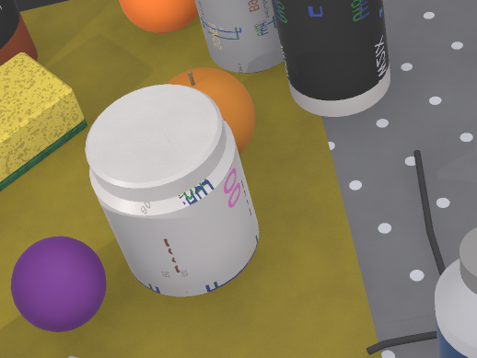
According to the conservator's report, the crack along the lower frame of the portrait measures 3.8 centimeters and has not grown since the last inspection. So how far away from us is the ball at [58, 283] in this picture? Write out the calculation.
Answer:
Real size ~ 5.2 cm
Edge pixels: (11, 283), (106, 283)
Size in the image = 106 - 11 = 95 px
Focal length ~ 960 px
Distance from the camera = focal length * real size / size in the image = 960 * 5.2 / 95 = 52.5 cm
